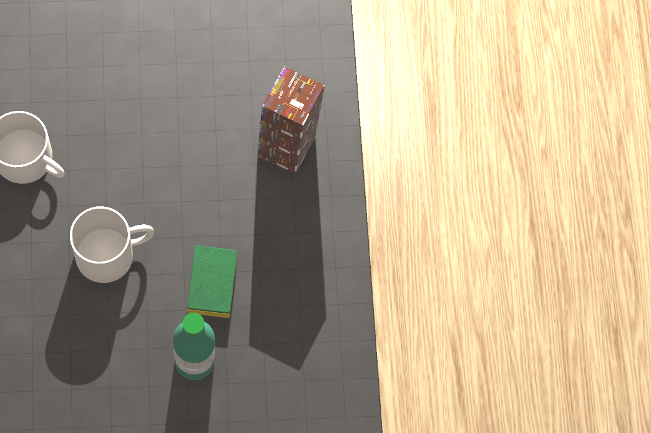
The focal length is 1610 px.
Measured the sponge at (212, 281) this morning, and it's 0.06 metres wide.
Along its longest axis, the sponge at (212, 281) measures 0.1 metres.
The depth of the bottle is 2.11 metres.
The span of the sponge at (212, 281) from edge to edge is 0.06 metres.
